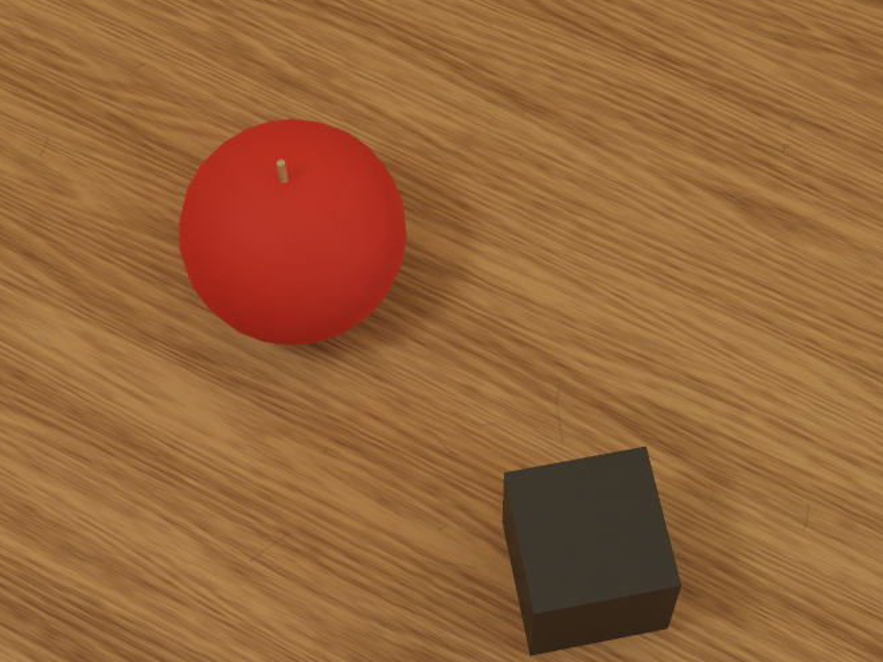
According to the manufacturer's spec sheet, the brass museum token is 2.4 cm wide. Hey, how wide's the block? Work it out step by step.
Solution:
Depth ≈ 54.1 cm
Opposite edges: (511, 565), (667, 534)
Apparent size = √((667 - 511)² + (565 - 534)²) = 159 px
Focal length ≈ 1840 px
Actual size = depth × apparent size / focal length = 54.1 × 159 / 1840 = 4.7 cm
